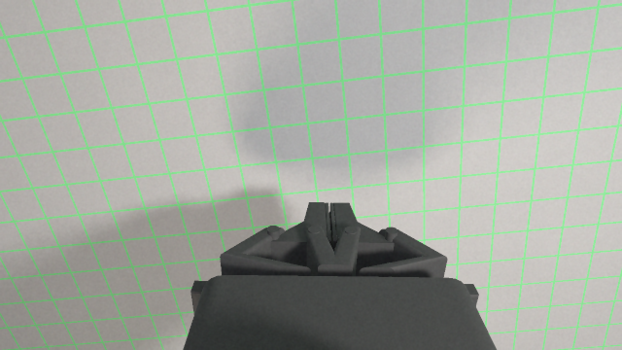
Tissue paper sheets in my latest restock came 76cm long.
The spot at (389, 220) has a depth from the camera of 24.1cm.
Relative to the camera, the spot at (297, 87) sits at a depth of 20.9cm.
